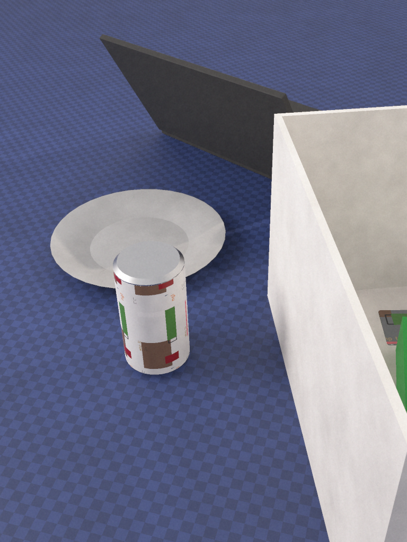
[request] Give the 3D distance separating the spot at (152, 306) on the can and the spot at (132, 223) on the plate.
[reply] Straight-line distance, the spot at (152, 306) on the can to the spot at (132, 223) on the plate: 29.1 cm.
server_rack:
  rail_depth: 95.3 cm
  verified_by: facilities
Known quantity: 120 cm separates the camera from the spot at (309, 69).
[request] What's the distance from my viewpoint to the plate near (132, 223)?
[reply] The range from the camera to the plate near (132, 223) is 81.3 cm.
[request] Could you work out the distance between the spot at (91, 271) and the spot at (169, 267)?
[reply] Measured in 3D, the distance from the spot at (91, 271) to the spot at (169, 267) is 19.4 cm.
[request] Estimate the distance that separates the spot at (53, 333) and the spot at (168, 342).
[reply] As the crow flies, the spot at (53, 333) to the spot at (168, 342) is 14 cm.
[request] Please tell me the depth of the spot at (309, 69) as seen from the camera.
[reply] The distance between the lens and the spot at (309, 69) is 120 cm.
